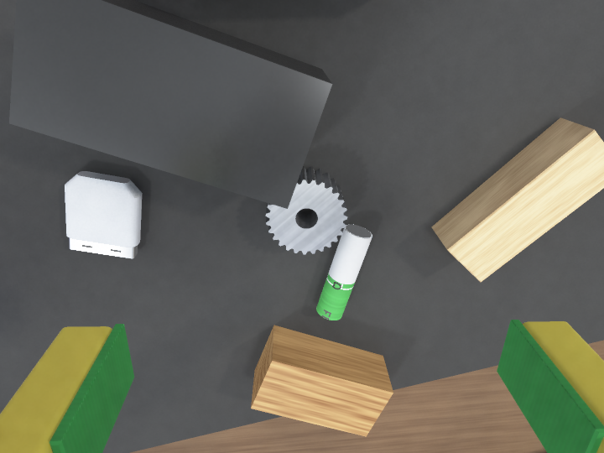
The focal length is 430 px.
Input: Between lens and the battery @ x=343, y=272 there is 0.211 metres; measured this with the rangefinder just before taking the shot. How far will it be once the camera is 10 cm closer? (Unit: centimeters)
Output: 11.1 cm
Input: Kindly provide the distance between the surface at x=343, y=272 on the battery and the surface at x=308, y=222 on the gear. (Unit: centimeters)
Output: Approximately 3.2 cm
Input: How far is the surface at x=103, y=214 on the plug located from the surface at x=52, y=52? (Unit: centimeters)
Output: Approximately 8.3 cm
